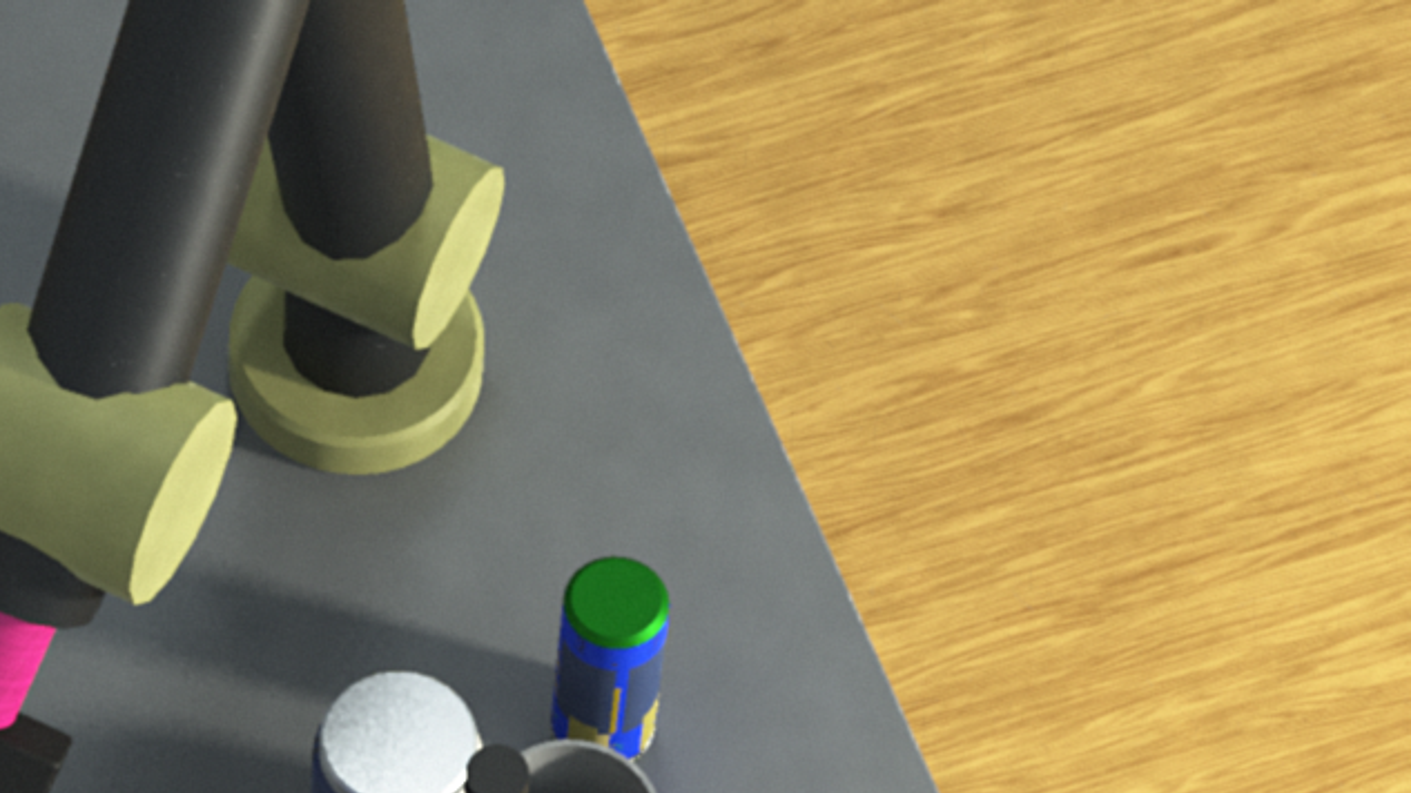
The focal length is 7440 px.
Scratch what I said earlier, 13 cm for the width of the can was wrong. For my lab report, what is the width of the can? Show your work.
Distance ≈ 371.2 cm
Endpoints: (558, 650), (660, 663)
Span in the image = √((660 − 558)² + (663 − 650)²) = 103 px
Actual span = distance × span in the image ÷ focal length = 371.2 × 103 ÷ 7440 = 5.1 cm
